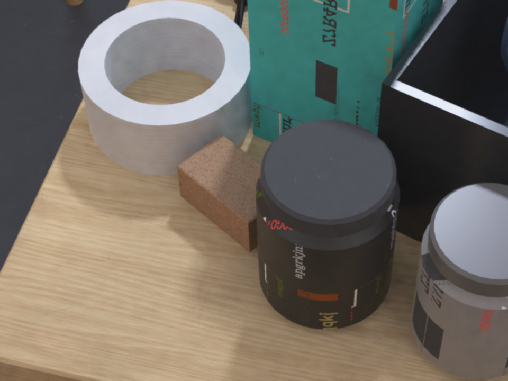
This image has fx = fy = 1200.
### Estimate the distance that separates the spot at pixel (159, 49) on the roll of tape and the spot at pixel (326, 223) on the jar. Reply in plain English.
The distance is about 243 mm.

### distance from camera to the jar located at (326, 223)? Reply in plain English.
About 604 mm.

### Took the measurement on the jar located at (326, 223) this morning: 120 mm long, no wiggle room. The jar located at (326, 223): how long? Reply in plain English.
It's 120 mm long.

